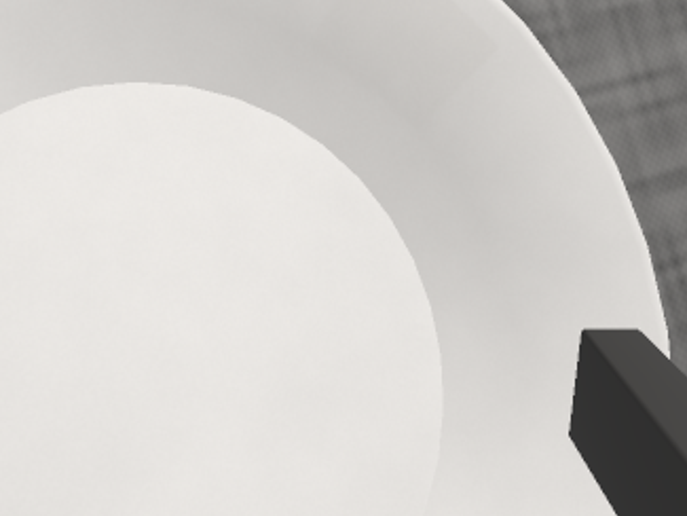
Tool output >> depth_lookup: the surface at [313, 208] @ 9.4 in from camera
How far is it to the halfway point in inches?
4.7 in
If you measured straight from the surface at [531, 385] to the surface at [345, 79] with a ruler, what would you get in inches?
About 3.9 in
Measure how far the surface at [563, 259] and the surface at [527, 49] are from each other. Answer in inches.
About 2.3 in
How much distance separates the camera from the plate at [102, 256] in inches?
About 8.5 in
